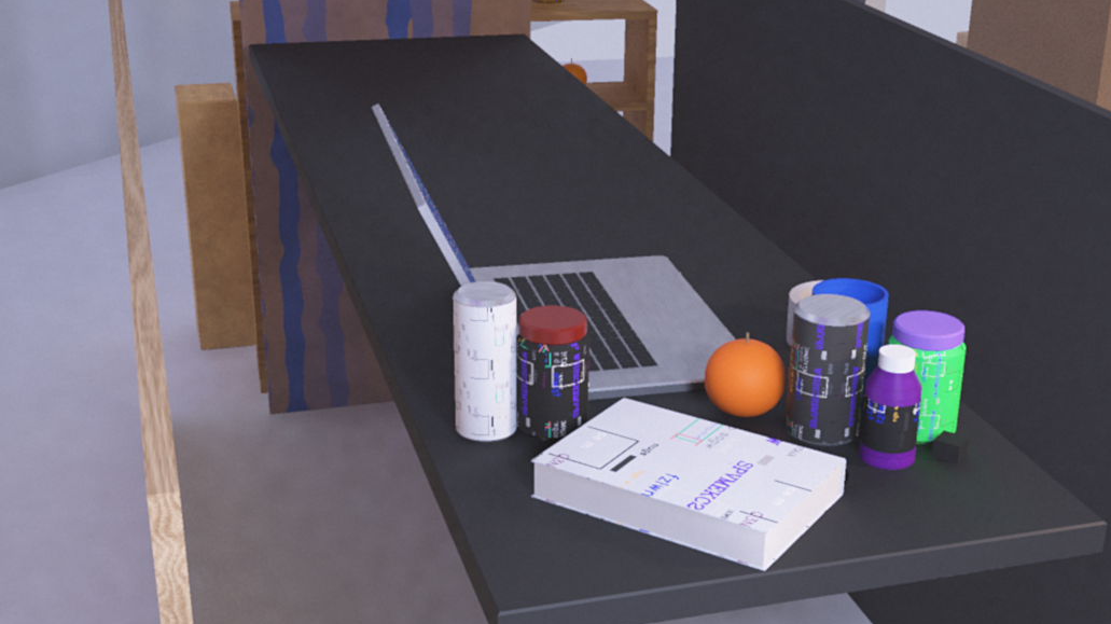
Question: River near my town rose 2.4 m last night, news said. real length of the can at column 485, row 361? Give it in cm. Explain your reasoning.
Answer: Depth ≈ 135.1 cm
Edge pixels: (484, 281), (484, 442)
Size in pixels = 442 - 281 = 161 px
Focal length ≈ 1570 px
Real size = depth * size in pixels / focal length = 135.1 * 161 / 1570 = 13.9 cm
